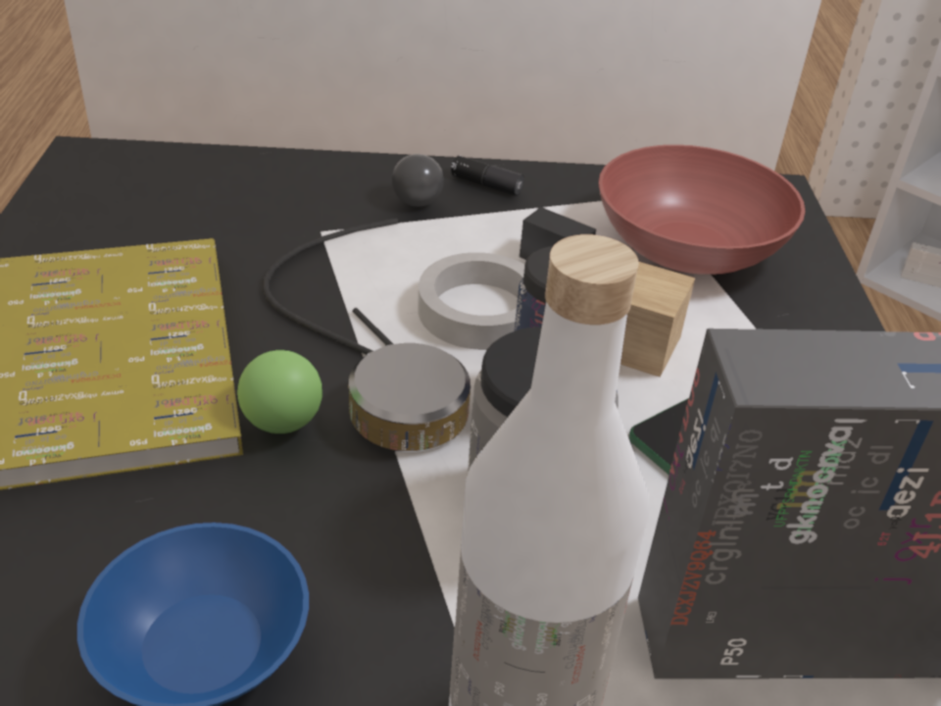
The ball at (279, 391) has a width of 55 millimeters.
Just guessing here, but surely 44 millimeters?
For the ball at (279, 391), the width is 55 millimeters.
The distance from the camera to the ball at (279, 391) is 659 millimeters.
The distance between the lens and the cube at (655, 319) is 738 millimeters.
